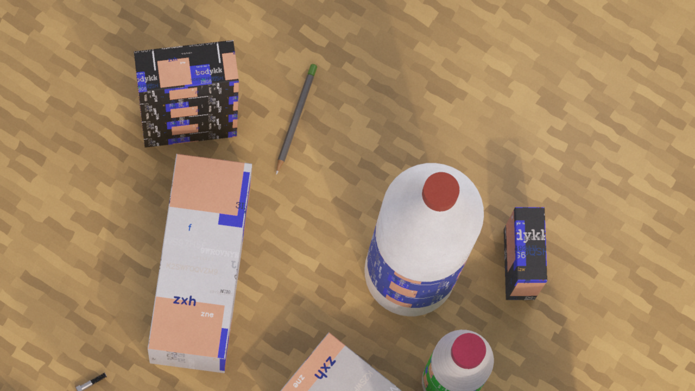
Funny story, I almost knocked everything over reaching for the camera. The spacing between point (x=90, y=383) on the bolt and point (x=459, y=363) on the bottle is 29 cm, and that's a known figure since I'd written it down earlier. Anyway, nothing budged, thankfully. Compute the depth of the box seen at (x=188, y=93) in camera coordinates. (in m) 1.64
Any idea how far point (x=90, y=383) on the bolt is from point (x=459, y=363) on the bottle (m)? 0.29
